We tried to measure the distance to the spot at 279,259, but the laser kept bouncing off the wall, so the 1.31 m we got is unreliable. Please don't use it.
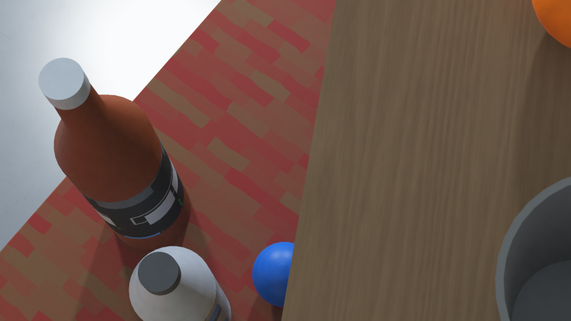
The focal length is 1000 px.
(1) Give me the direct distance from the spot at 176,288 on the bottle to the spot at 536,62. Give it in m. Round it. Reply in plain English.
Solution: Roughly 0.37 m.
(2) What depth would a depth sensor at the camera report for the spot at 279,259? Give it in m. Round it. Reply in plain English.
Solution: It's 0.85 m away.
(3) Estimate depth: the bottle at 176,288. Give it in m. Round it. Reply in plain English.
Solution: Roughly 0.75 m.
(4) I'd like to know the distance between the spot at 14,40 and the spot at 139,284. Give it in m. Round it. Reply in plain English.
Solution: Just about 1.05 m.
